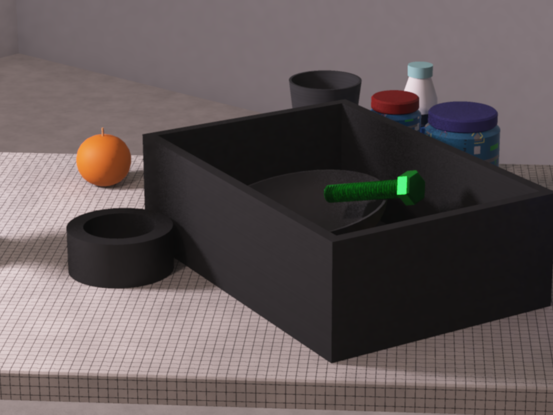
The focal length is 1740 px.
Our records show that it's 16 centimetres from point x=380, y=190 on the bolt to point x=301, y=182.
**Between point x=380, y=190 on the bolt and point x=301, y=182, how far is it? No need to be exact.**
16 centimetres

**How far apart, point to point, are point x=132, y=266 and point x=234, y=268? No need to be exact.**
roughly 12 centimetres

